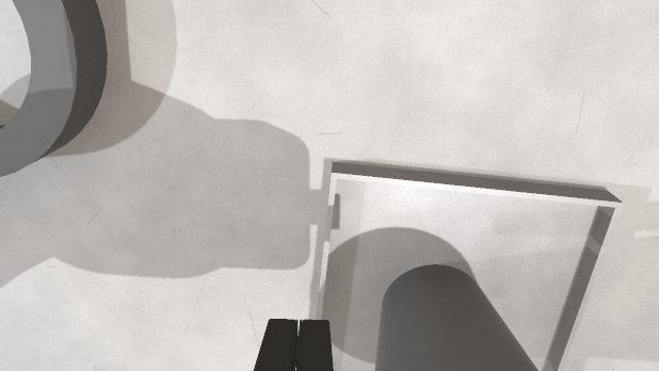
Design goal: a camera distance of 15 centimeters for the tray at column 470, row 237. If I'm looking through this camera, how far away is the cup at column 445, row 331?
roughly 17 centimeters
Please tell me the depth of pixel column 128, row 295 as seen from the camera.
roughly 24 centimeters
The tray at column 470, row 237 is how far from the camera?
roughly 22 centimeters
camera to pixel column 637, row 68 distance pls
roughly 19 centimeters
